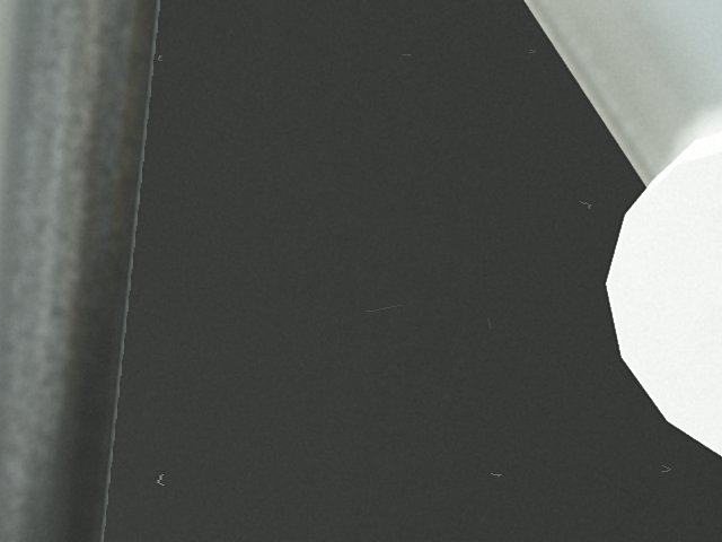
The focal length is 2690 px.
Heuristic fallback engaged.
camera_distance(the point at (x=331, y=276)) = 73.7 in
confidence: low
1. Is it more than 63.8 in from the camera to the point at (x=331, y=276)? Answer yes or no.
No
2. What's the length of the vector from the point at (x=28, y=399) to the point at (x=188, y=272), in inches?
It's about 20.1 in.
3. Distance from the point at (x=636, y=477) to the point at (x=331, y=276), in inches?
About 7.1 in apart.
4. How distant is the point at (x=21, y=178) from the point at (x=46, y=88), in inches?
They're about 0.7 in apart.
